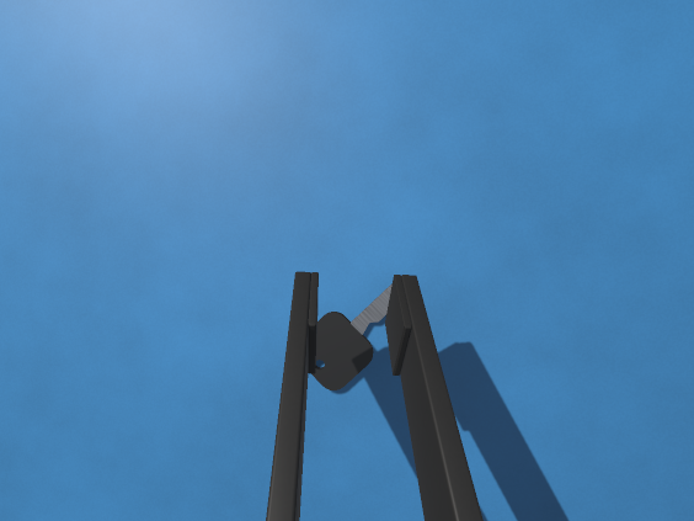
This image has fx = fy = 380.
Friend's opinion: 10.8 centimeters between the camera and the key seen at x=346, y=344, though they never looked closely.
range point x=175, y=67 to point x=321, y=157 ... 6.9 centimeters
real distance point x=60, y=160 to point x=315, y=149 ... 10.7 centimeters
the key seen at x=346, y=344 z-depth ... 14.6 centimeters
